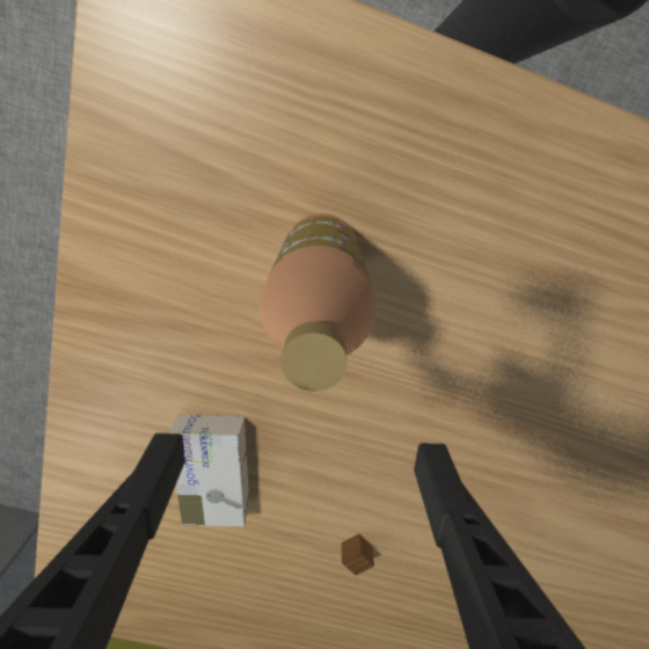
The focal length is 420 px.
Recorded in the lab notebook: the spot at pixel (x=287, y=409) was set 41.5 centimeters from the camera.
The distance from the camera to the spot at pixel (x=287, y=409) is 41.5 centimeters.
